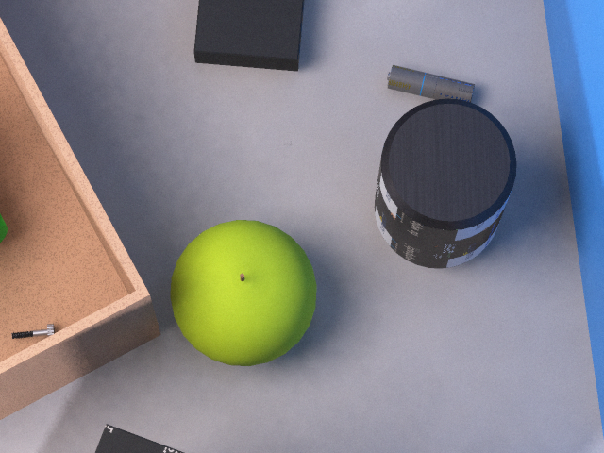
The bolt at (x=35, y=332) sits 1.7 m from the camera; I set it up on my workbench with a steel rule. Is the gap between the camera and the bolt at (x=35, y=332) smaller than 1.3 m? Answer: no
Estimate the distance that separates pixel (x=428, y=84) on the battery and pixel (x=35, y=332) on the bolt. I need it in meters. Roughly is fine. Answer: 0.3
